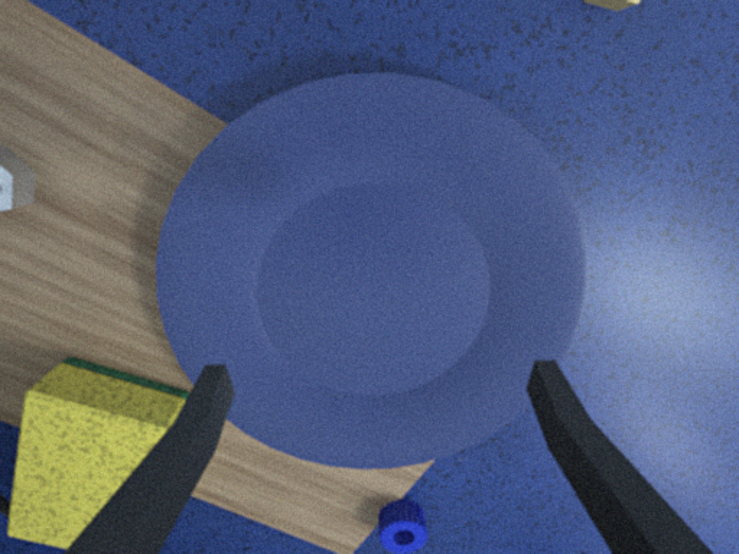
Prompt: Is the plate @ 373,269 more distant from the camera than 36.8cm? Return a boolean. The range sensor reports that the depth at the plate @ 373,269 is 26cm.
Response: false

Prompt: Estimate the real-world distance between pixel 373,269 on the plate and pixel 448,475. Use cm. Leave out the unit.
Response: 19.1

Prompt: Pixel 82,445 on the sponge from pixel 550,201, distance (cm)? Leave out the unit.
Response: 32

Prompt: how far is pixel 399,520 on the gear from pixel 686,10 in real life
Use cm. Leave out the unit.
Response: 37.5

